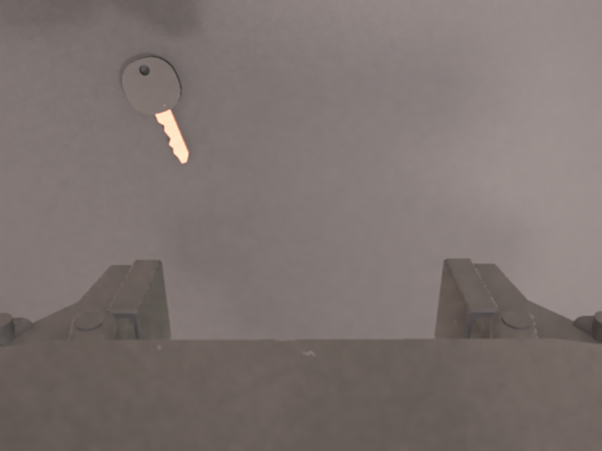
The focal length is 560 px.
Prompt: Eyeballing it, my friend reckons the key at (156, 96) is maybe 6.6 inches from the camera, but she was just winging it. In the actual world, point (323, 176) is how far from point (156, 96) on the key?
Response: 2.9 inches.

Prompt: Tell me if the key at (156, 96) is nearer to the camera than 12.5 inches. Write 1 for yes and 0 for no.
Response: 1

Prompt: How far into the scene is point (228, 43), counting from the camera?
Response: 8.2 inches.

